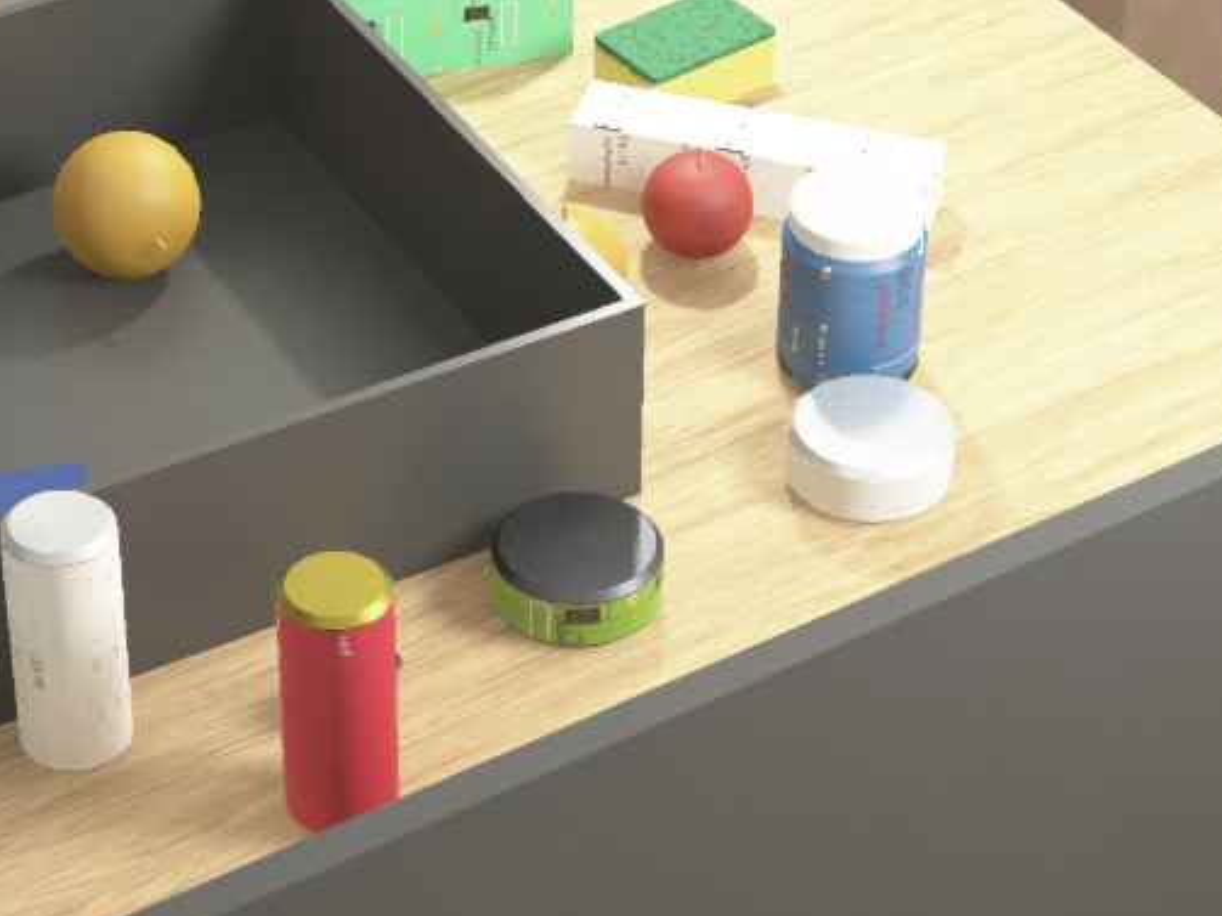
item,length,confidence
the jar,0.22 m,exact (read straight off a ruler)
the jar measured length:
0.22 m
